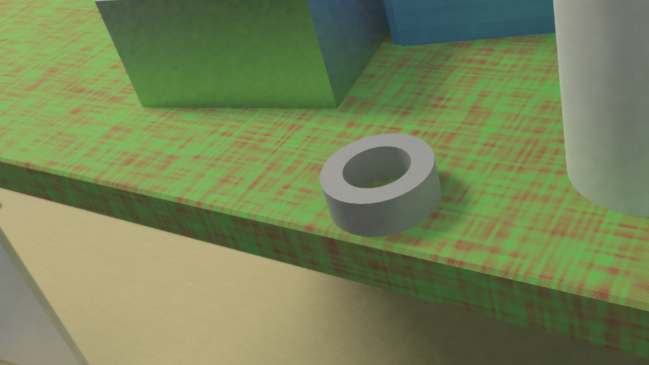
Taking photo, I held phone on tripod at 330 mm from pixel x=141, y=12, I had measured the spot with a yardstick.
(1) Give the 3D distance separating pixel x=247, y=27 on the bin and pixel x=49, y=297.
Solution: roughly 933 mm
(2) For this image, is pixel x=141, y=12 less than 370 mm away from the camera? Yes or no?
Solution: yes
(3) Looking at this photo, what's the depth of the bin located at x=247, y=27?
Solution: roughly 312 mm
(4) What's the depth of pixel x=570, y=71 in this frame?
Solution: roughly 214 mm
